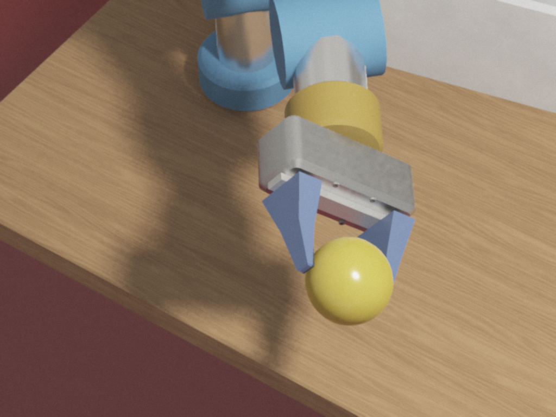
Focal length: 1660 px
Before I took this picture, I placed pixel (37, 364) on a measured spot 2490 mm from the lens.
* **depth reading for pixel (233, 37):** 1532 mm
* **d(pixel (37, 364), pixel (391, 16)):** 1118 mm
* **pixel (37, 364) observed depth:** 2490 mm
